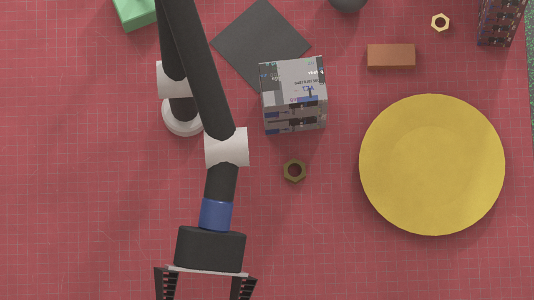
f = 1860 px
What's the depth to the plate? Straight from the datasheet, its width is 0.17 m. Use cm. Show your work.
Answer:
True size ≈ 17.0 cm, as given
Edges: (364, 137), (499, 191)
Size in the image = √((499 − 364)² + (191 − 137)²) = 145 px
Distance from the camera = focal length × true size / size in the image = 1860 × 17.0 / 145 = 218.1 cm
